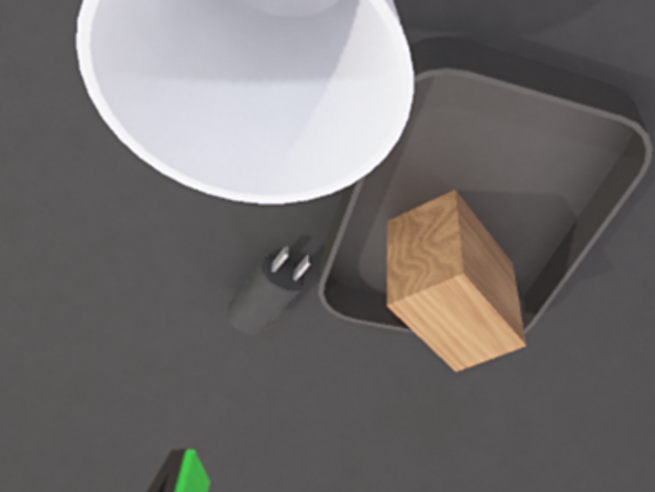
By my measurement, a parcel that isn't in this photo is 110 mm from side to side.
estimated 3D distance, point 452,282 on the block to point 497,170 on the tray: 64 mm
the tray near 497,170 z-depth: 343 mm
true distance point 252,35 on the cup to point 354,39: 43 mm
